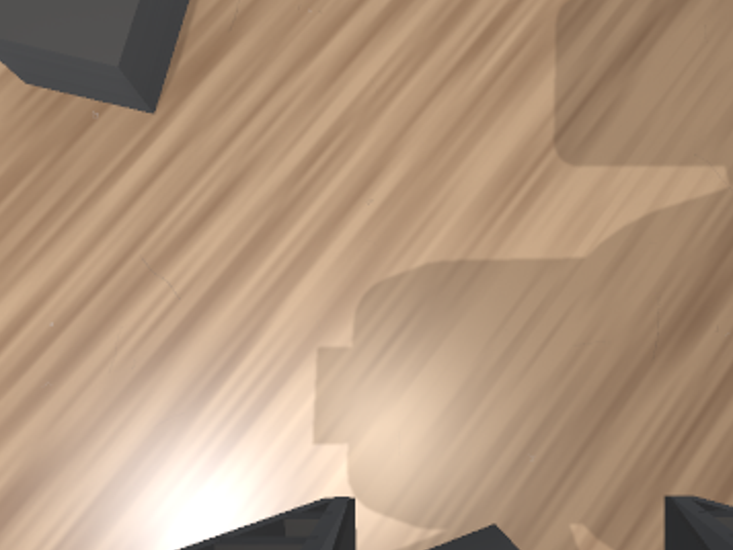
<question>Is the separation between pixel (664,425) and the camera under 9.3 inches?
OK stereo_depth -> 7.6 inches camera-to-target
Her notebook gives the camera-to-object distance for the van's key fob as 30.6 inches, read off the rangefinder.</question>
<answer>Yes</answer>
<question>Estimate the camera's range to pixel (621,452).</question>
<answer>About 7.6 inches</answer>
